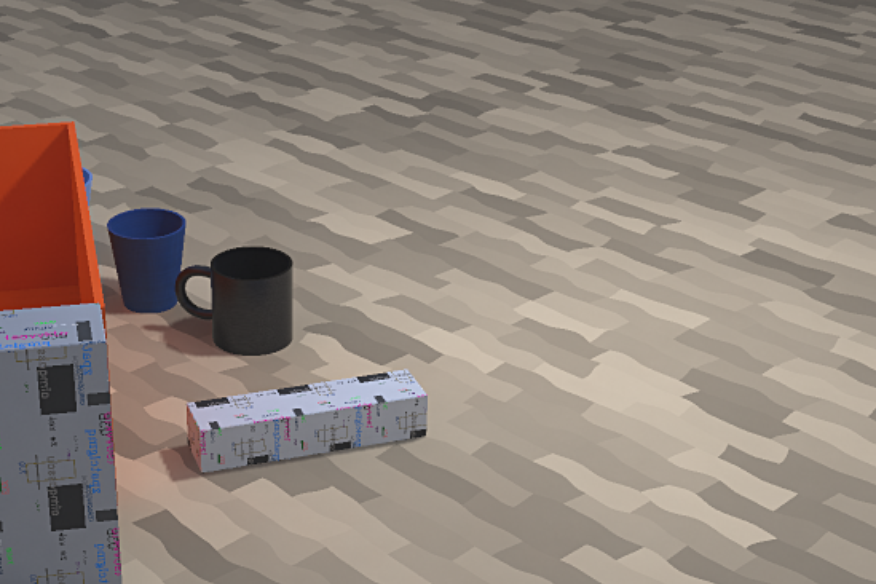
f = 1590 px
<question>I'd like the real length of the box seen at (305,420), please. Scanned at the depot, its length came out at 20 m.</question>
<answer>I think there's been a mix-up: it looks like 20 centimetres, not 20 m.</answer>
